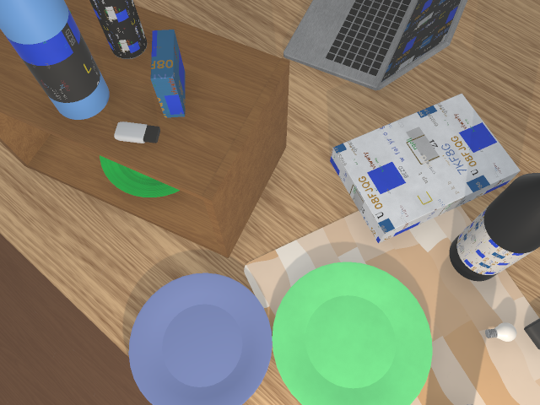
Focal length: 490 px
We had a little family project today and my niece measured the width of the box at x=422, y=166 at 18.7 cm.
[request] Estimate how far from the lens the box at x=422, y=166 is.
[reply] 86.2 cm
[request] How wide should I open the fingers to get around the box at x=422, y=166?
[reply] 18.7 cm
